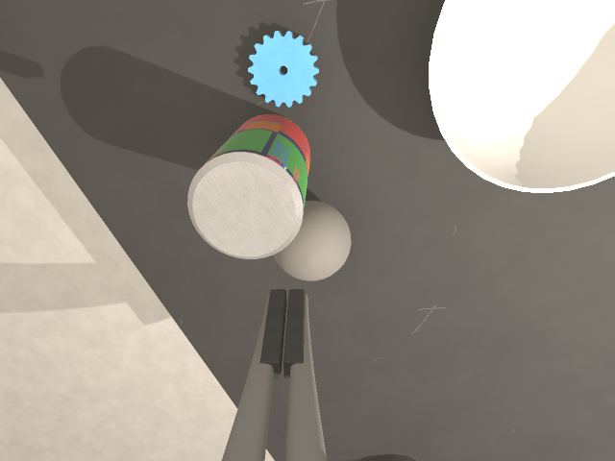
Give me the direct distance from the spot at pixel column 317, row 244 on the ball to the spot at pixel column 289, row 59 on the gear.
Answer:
I'd say 5.4 in.
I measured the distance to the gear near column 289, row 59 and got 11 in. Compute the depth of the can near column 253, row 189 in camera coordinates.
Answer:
That's 8.2 in.
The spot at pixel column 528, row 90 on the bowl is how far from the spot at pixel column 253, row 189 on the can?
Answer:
Straight line: 8.9 in.
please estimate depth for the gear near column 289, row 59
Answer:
It's 11 in, as stated.
